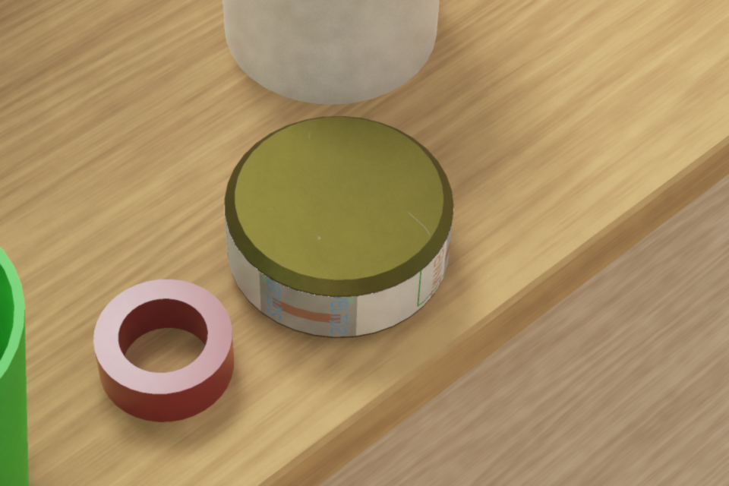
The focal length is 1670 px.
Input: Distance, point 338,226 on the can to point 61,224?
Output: Approximately 116mm
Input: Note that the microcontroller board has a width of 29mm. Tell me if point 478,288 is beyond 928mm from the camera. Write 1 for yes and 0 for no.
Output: 0
